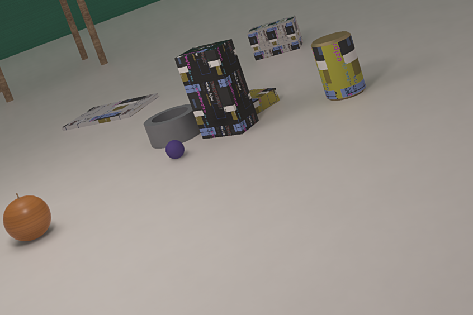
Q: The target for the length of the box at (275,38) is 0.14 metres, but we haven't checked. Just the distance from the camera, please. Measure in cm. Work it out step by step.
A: Real size: about 13.2 cm
Edges: (250, 45), (299, 31)
Size in pixels = sqrt((299 - 250)^2 + (45 - 31)^2) = 51 px
Focal length: about 740 px
Distance from the camera = focal length * real size / size in pixels = 740 * 13.2 / 51 = 191.5 cm
